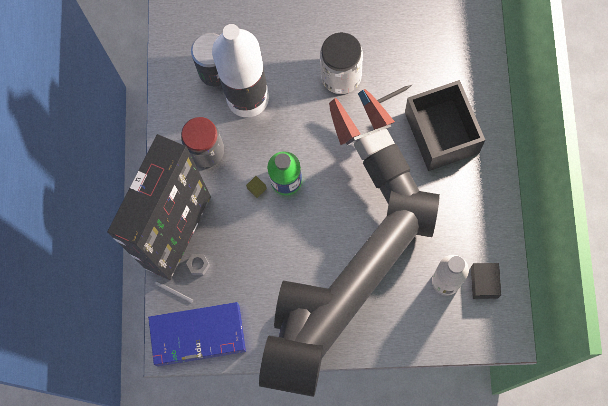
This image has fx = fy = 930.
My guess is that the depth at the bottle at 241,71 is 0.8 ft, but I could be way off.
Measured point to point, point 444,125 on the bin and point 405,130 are 0.3 ft apart.
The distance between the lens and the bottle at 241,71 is 5.6 ft.
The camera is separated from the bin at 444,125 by 6.3 ft.
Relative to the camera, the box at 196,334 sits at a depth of 5.8 ft.
